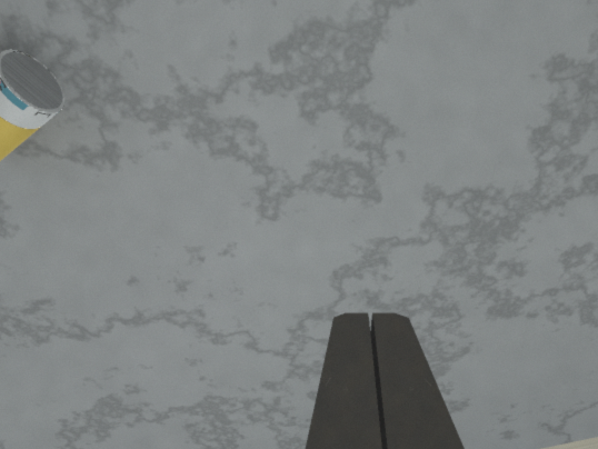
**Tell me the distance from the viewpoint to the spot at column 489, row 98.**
Its depth is about 22.1 centimeters.

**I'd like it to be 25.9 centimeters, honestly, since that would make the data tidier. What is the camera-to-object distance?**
Depth: 22.1 centimeters.

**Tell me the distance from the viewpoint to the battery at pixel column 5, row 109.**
Close to 19.1 centimeters.

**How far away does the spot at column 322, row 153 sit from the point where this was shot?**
Roughly 23.7 centimeters.

